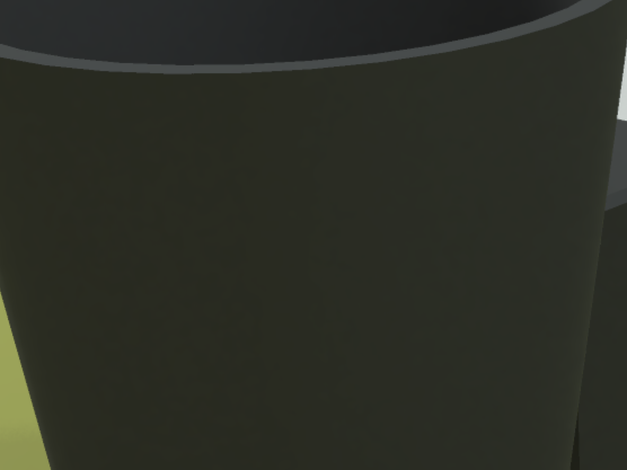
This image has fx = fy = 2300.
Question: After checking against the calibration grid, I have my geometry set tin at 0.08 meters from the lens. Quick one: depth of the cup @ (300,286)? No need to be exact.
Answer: 0.23 meters

